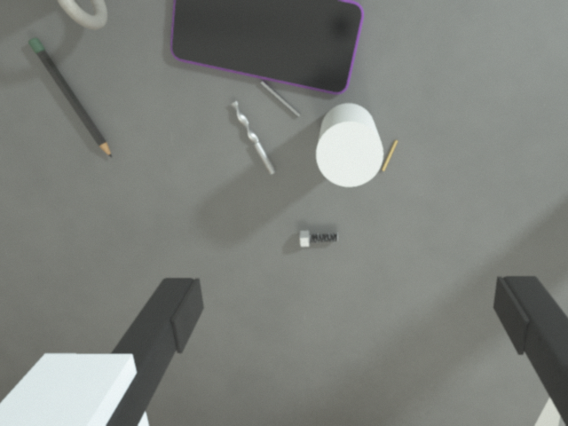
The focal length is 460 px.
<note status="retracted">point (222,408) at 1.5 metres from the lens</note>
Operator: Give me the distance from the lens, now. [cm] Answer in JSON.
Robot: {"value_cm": 56.5}
